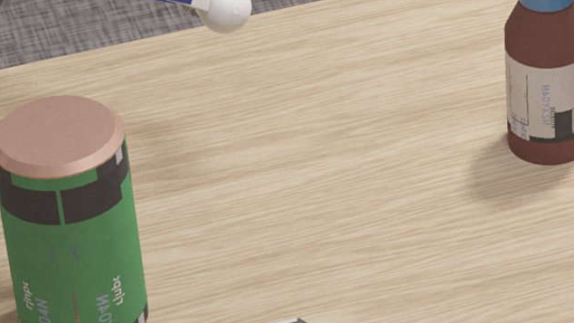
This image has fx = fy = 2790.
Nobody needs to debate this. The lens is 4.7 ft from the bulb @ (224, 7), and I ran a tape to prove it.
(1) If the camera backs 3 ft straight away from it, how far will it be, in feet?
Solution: 7.7 ft.
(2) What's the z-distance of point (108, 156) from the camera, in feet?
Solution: Approximately 4.4 ft.
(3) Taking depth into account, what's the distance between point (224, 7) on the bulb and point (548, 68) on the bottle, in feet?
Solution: Approximately 0.6 ft.
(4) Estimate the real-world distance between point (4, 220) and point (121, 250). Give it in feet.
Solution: Approximately 0.2 ft.
